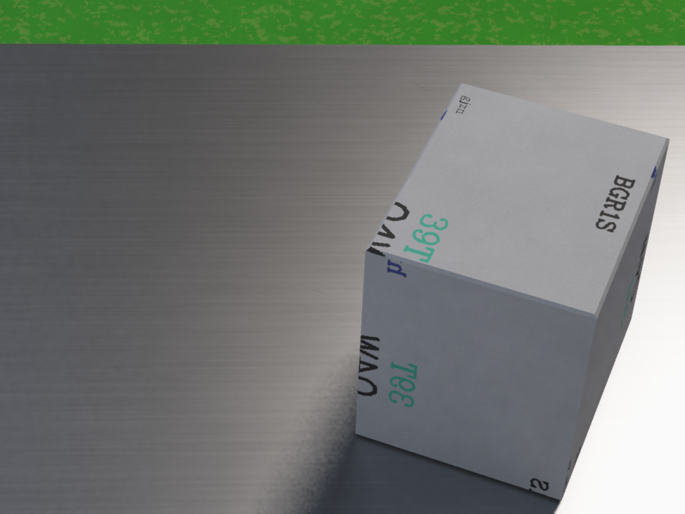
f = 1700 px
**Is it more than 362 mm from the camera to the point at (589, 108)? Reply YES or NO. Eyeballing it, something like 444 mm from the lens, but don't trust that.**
YES

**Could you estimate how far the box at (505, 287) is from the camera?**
411 mm

